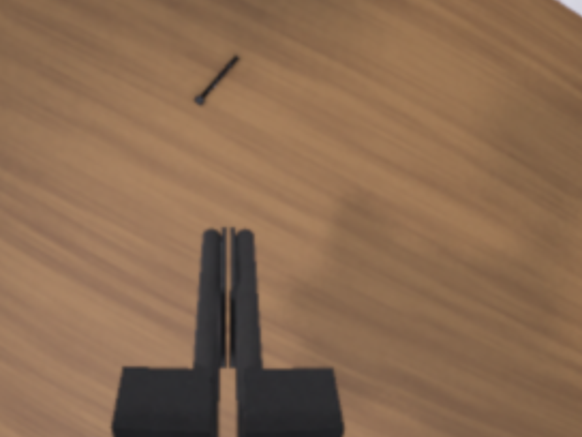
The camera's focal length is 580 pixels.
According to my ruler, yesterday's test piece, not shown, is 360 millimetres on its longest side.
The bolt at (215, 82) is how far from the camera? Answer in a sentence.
The camera is separated from the bolt at (215, 82) by 236 millimetres.
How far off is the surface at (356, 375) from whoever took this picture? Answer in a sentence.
The range from the camera to the surface at (356, 375) is 240 millimetres.
